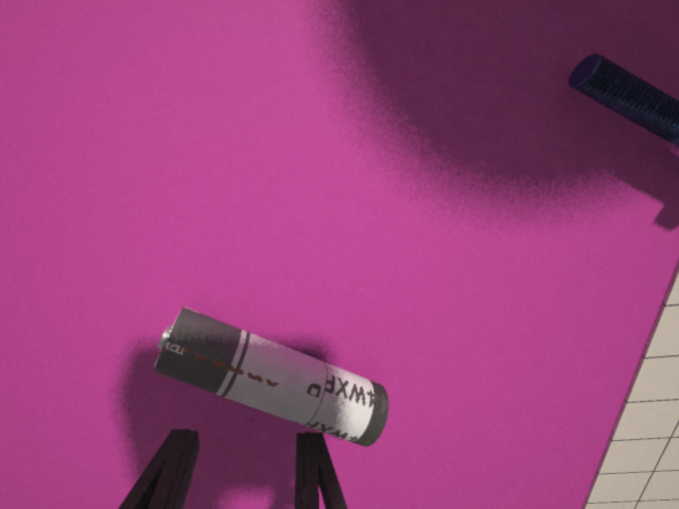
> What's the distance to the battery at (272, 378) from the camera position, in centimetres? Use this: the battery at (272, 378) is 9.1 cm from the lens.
9.1 cm
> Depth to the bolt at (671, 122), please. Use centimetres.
about 7.3 cm
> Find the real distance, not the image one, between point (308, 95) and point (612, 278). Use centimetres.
about 8.6 cm
